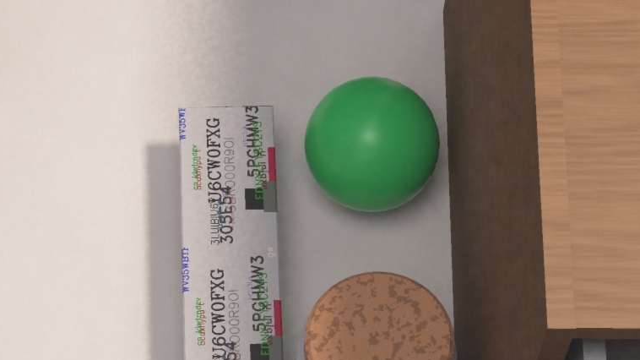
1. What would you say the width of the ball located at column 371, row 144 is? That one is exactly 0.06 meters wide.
0.06 meters
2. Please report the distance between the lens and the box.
roughly 0.998 meters
